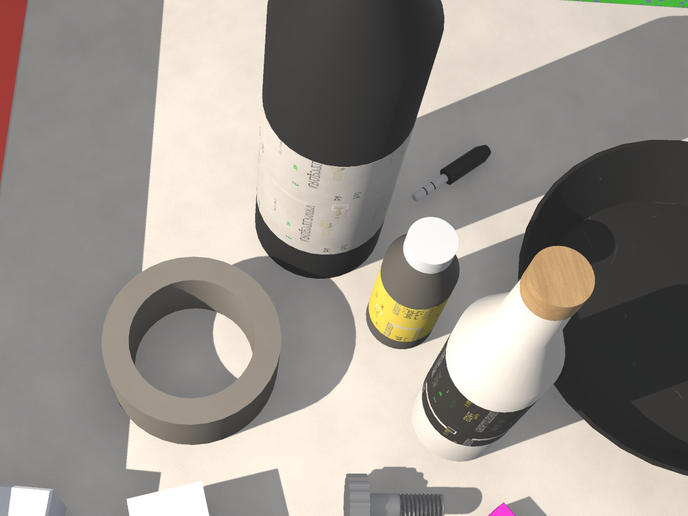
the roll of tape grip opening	10.6 centimeters.
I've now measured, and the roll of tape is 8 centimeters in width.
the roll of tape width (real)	8 centimeters.
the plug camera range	55 centimeters.
